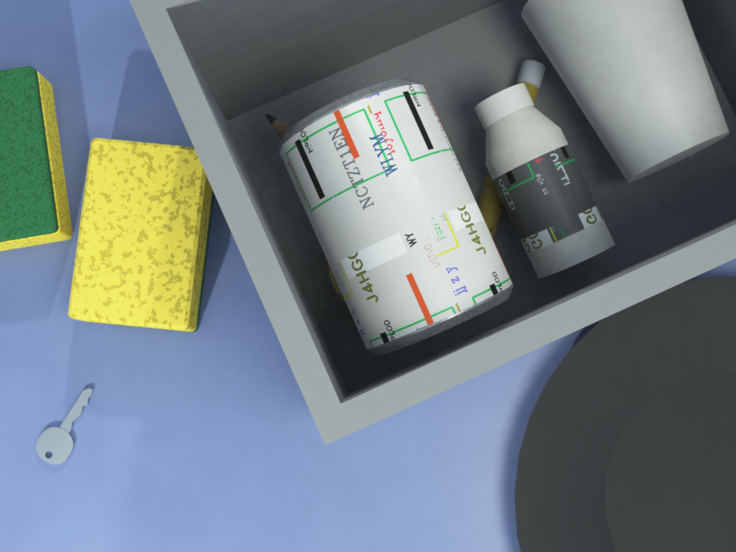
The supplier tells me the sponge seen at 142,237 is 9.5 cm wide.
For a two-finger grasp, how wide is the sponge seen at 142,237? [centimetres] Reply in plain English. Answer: 9.5 cm wide.
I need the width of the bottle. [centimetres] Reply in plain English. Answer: 6 cm
